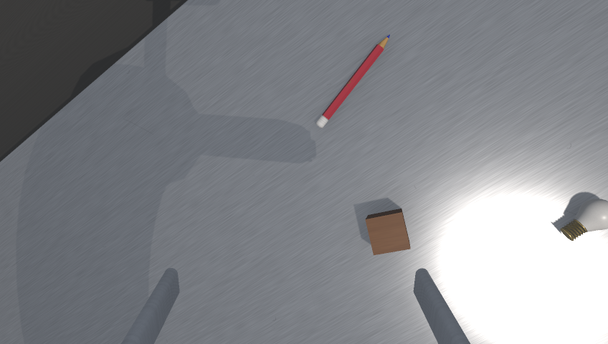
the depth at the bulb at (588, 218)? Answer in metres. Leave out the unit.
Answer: 0.318
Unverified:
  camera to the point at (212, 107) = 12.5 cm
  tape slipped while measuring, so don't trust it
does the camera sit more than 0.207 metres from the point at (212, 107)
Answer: Yep
